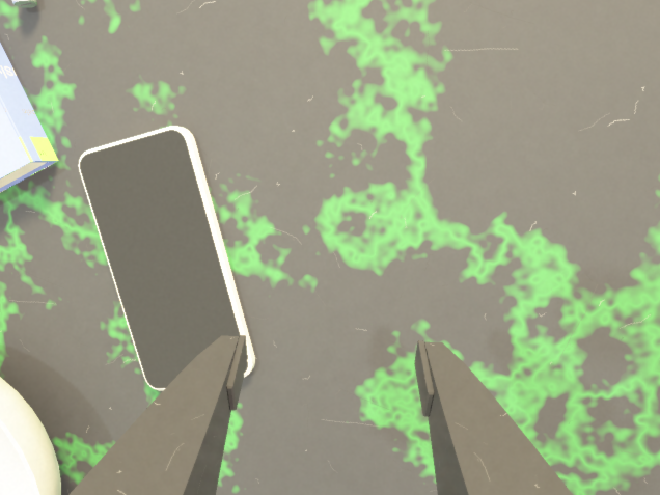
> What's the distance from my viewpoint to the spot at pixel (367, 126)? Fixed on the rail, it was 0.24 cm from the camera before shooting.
That 0.24 cm doesn't fit this picture. I'd estimate 0.24m.
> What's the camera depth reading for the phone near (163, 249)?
0.26m
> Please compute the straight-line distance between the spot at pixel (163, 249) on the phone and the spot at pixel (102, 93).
0.09m
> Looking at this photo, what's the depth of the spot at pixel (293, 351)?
0.27m
